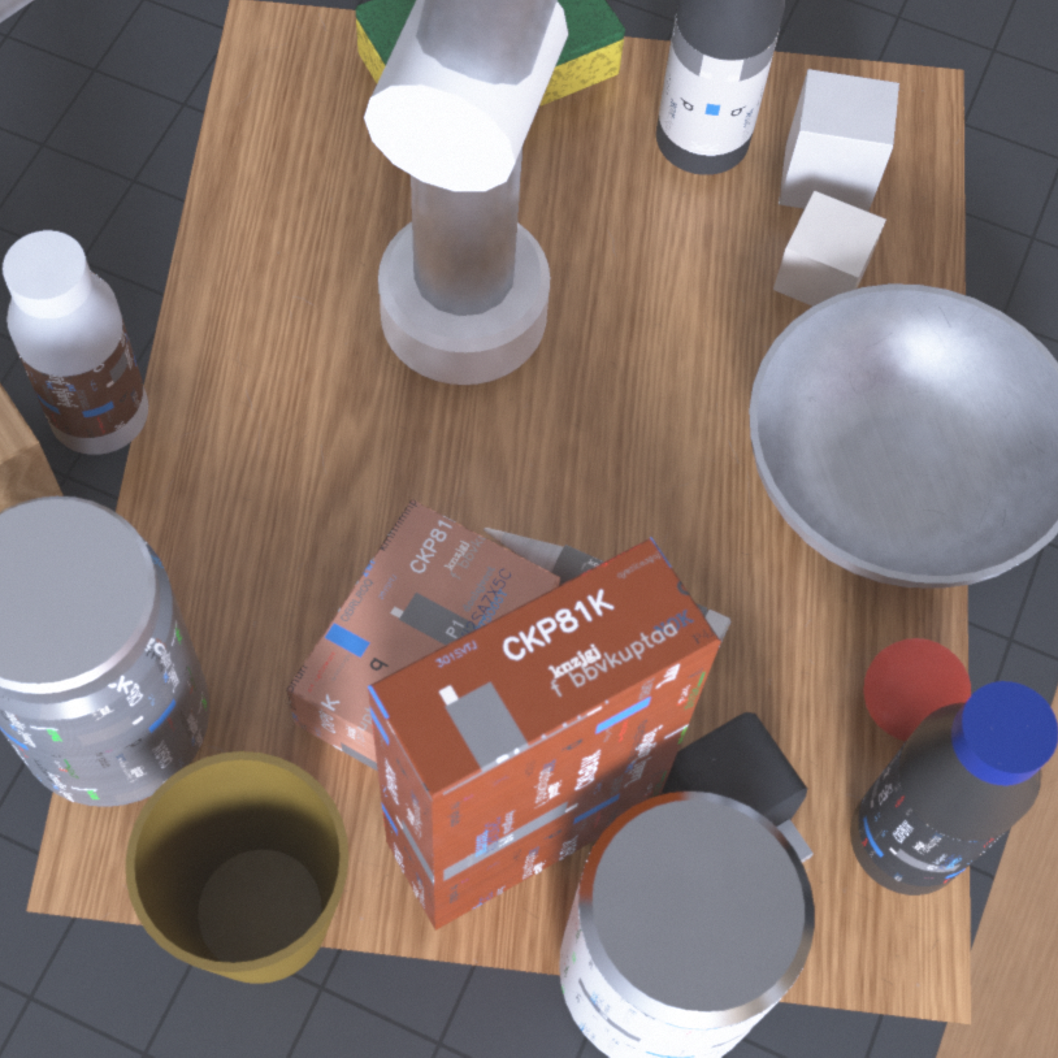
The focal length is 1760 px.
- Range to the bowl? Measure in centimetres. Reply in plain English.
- The range from the camera to the bowl is 73.7 cm.
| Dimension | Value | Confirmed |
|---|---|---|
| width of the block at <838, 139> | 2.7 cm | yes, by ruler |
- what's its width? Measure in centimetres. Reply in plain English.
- The true width of the block at <838, 139> is 2.7 cm.
